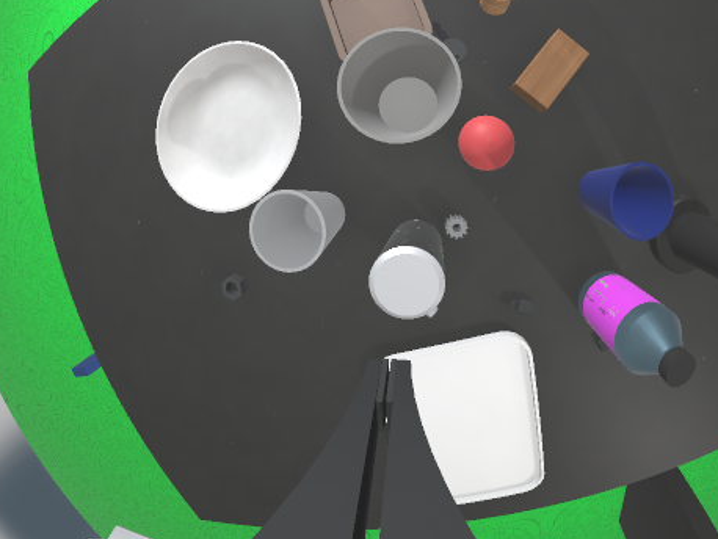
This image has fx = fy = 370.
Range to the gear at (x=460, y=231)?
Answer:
approx. 13 inches
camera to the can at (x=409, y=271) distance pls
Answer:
approx. 10 inches
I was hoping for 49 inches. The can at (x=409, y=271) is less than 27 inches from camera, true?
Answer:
yep
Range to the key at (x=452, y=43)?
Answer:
approx. 12 inches
